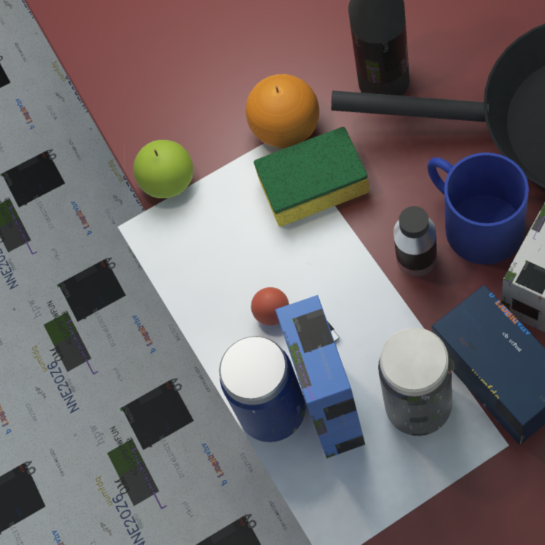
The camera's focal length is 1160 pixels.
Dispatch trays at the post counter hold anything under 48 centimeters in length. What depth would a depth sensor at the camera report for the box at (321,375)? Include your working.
Physical span ≈ 4.0 cm
Opposite edges: (300, 384), (344, 368)
Apparent span = √((344 - 300)² + (384 - 368)²) = 47 px
Distance from the camera = focal length × physical span / apparent span = 1160 × 4.0 / 47 = 98.7 cm
